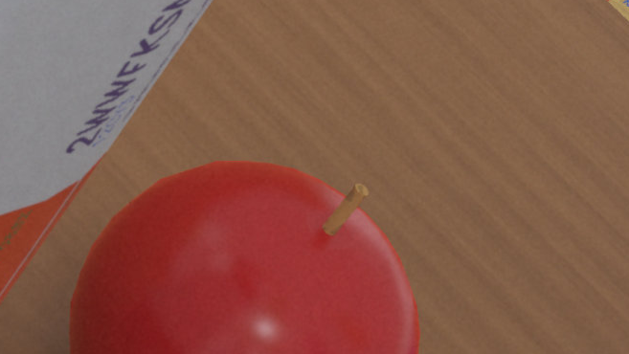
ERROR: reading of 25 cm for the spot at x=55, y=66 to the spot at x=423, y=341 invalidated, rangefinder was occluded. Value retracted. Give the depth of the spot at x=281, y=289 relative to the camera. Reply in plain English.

35.2 cm from the camera.

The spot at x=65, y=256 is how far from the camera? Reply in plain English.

Its depth is about 41.2 cm.

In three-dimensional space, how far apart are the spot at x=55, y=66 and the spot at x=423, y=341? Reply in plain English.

About 23.8 cm apart.

